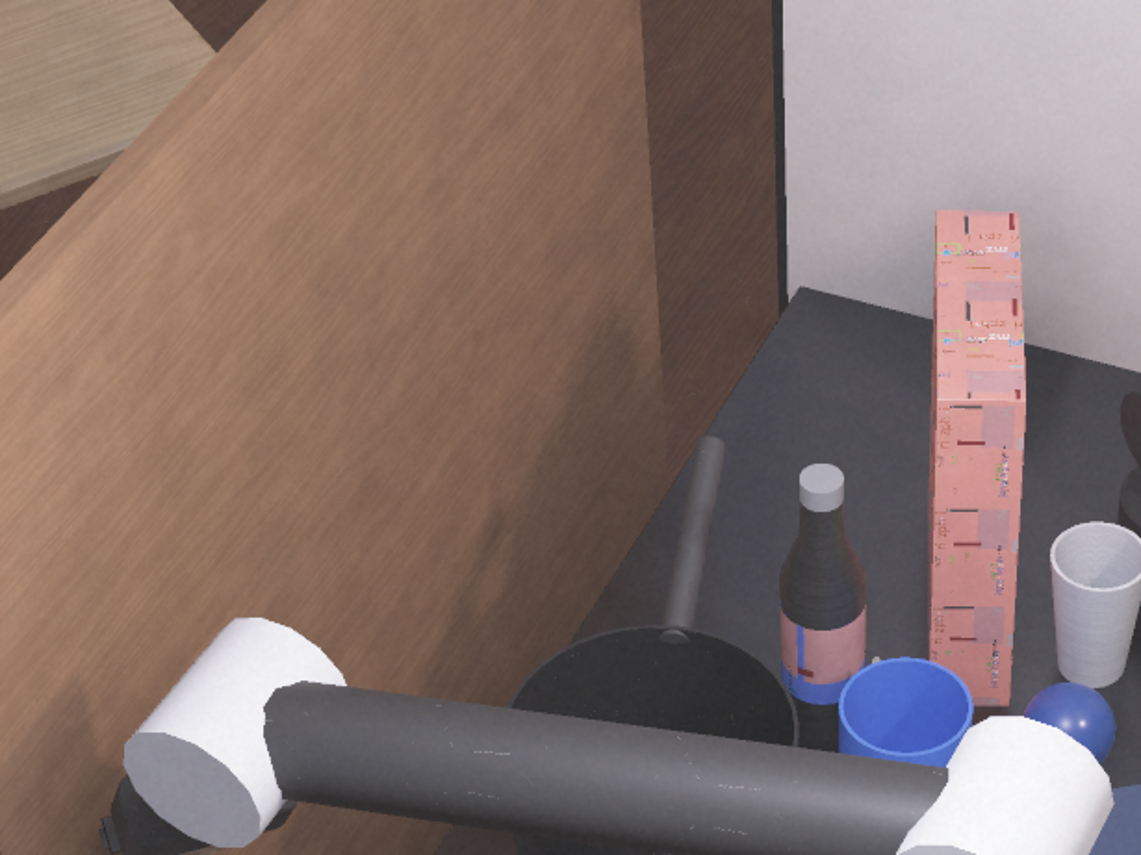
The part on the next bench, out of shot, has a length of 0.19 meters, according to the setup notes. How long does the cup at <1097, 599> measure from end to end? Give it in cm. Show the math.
Distance from the camera ≈ 215.8 cm
Opposite edges: (1100, 523), (1100, 687)
Size in pixels = 687 - 523 = 164 px
Focal length ≈ 2970 px
Physical size = distance from the camera * size in pixels / focal length = 215.8 * 164 / 2970 = 11.9 cm
